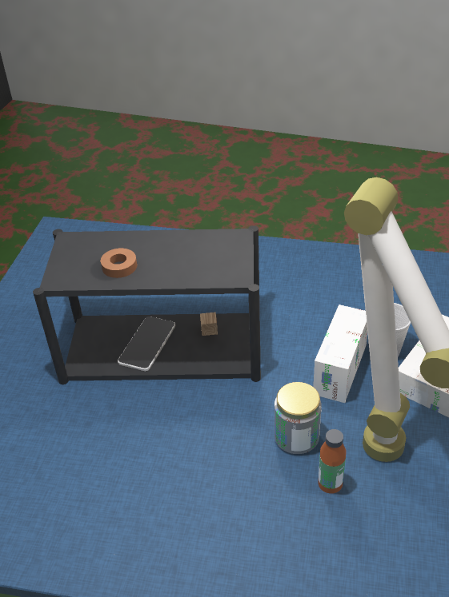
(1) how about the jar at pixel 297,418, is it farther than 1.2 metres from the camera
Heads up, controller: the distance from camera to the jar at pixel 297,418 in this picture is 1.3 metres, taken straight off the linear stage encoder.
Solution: yes
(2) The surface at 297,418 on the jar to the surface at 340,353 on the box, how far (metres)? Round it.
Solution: 0.2 metres
